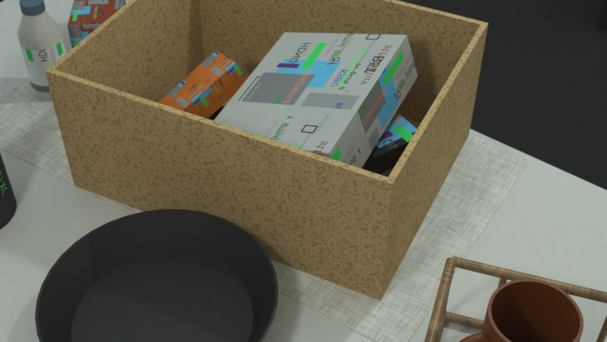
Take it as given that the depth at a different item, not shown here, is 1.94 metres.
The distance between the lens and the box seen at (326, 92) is 0.92 metres.
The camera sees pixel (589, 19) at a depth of 2.81 metres.
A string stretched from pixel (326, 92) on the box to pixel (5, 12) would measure 0.64 metres.
